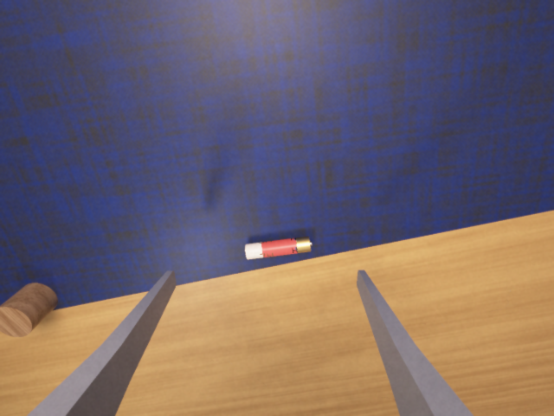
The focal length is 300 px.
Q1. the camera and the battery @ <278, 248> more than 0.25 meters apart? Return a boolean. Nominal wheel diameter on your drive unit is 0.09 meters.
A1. False

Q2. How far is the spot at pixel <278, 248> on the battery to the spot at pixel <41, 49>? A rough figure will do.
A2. Around 0.18 meters.

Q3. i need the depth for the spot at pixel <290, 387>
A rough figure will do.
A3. The spot at pixel <290, 387> sits about 0.27 meters away.

